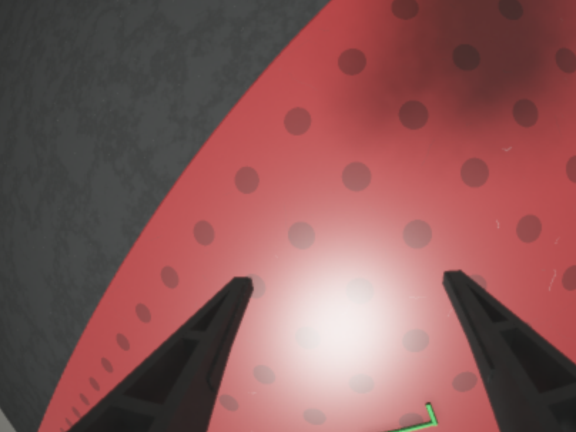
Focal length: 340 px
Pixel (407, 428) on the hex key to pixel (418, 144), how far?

It comes to 171 millimetres.

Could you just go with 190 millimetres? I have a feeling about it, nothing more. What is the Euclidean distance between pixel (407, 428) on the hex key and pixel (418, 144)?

Roughly 171 millimetres.

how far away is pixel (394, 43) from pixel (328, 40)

Just about 35 millimetres.

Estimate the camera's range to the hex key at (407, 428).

Roughly 177 millimetres.

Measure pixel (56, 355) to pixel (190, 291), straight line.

2328 millimetres or so.

